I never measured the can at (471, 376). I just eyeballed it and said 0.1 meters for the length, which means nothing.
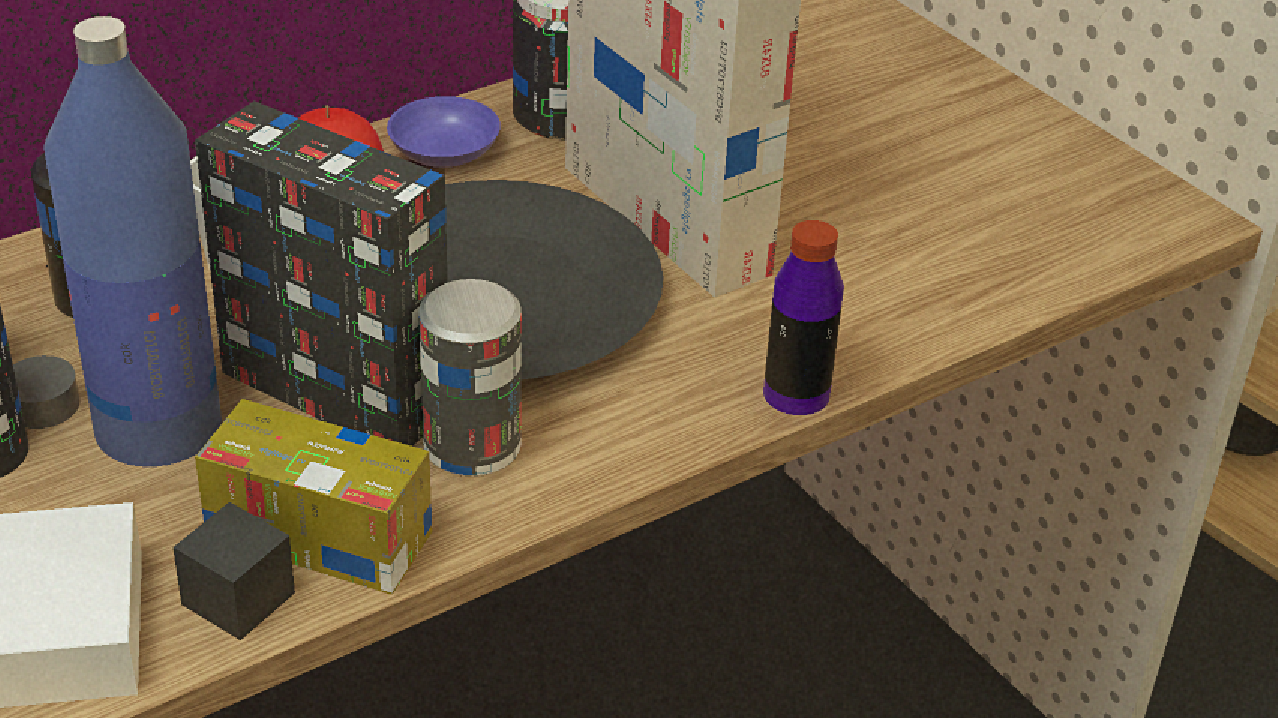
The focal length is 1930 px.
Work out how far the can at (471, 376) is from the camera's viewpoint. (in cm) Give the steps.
Actual size ~ 13.3 cm
Edge pixels: (470, 279), (470, 475)
Size in the image = 475 - 279 = 196 px
Depth = focal length * actual size / size in the image = 1930 * 13.3 / 196 = 131.0 cm
